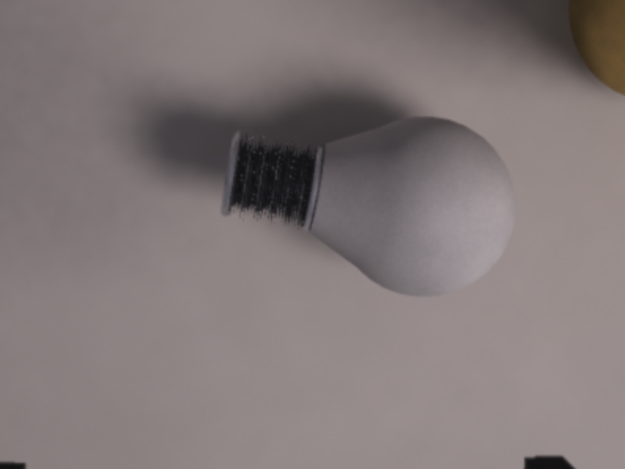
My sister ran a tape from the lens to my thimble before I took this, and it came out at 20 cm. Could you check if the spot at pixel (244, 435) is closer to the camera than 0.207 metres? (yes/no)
no
